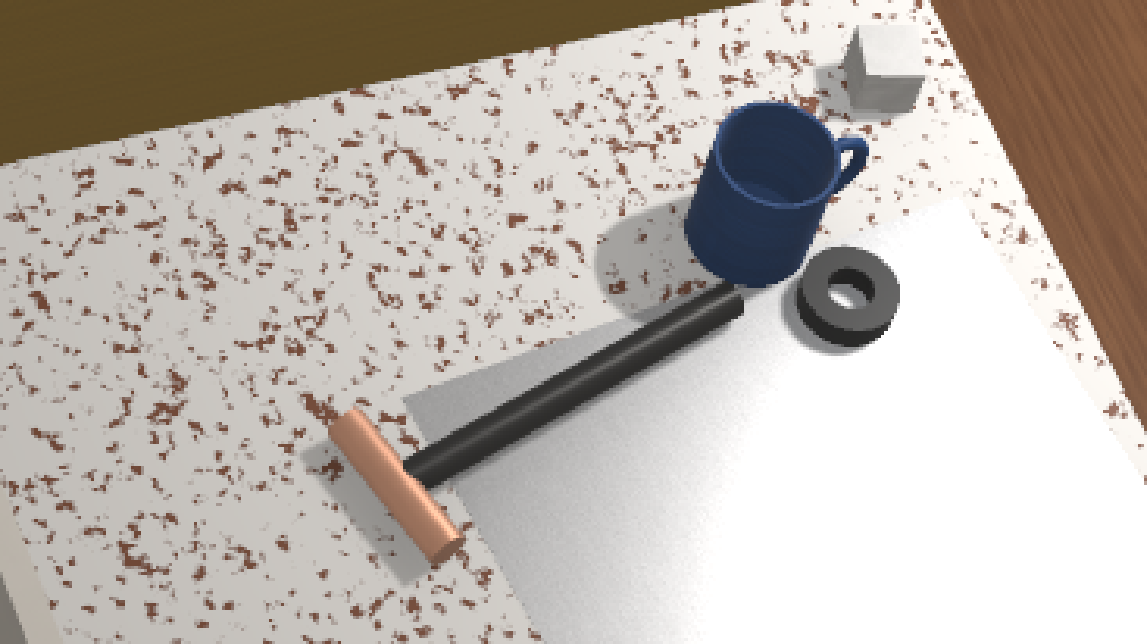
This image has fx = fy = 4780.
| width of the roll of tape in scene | 0.06 metres |
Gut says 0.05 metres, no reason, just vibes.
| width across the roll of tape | 0.06 metres |
